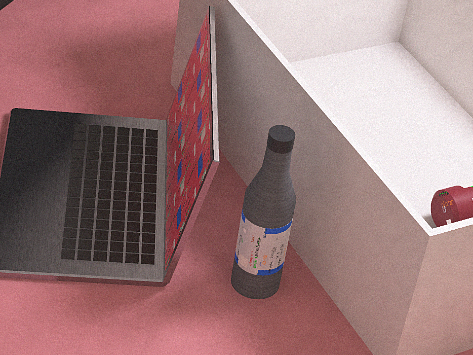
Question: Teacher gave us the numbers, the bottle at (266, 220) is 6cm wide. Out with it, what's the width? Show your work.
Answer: True span = 6.0 cm, as given
No estimate is needed, so the answer is 6.0 cm.
